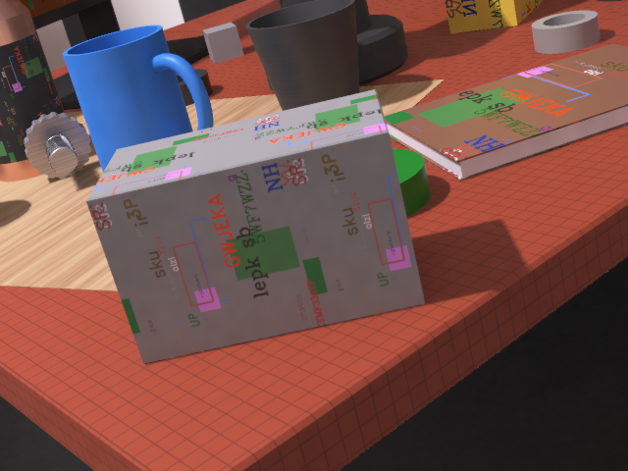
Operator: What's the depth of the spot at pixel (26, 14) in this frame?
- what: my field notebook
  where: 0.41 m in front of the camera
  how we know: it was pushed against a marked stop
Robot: ~0.71 m
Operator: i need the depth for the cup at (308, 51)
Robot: ~0.66 m
